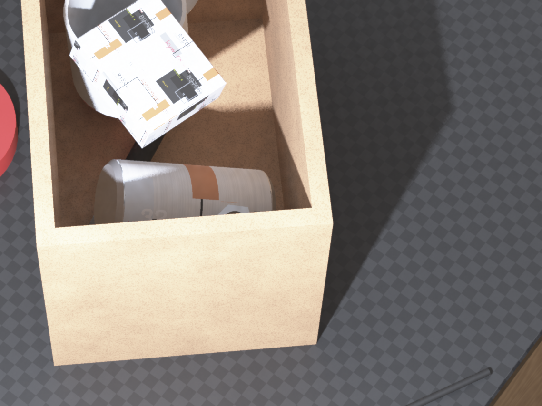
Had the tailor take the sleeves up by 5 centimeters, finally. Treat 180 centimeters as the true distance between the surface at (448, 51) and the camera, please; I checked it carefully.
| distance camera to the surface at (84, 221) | 172 centimeters |
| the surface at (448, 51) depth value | 180 centimeters |
